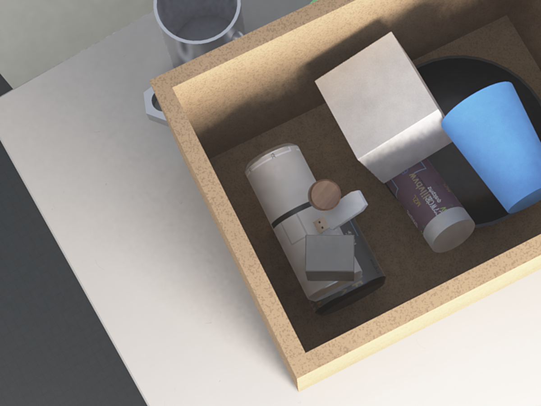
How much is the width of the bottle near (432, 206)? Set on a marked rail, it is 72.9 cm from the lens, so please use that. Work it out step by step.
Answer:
Depth ~ 72.9 cm (your figure)
Opposite edges: (412, 220), (452, 192)
Size in the image = sqrt((452 - 412)**2 + (220 - 192)**2) = 49 px
Focal length ~ 960 px
Actual size = depth * size in the image / focal length = 72.9 * 49 / 960 = 3.7 cm
